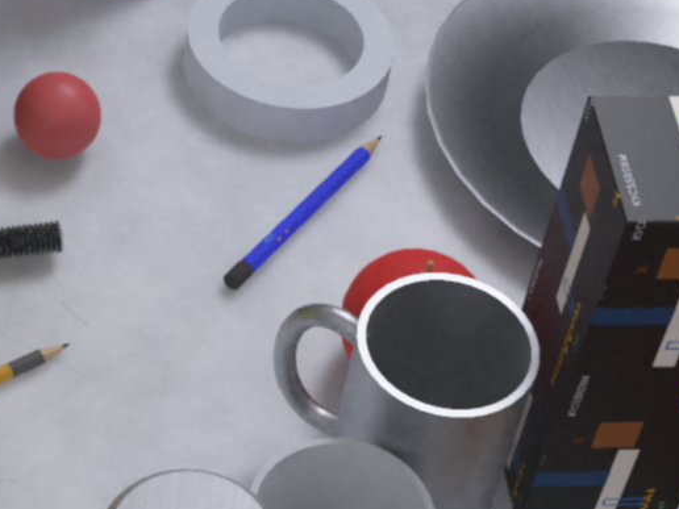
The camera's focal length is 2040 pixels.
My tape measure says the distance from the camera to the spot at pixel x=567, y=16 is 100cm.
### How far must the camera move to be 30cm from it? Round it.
70cm.

